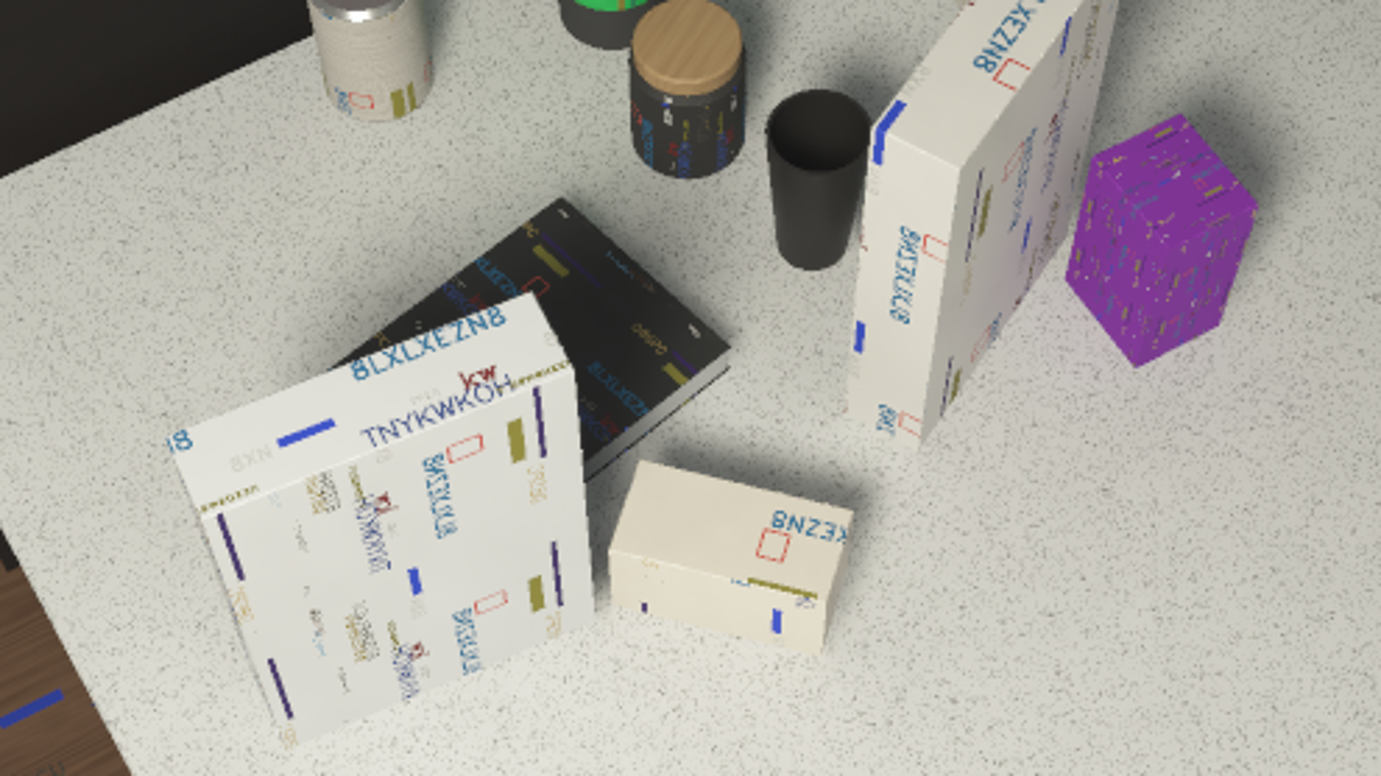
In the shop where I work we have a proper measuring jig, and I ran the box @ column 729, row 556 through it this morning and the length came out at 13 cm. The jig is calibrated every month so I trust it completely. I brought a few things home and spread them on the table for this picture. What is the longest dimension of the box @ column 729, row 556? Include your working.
Physical span ≈ 13.0 cm (given)
So the length is 13.0 cm.
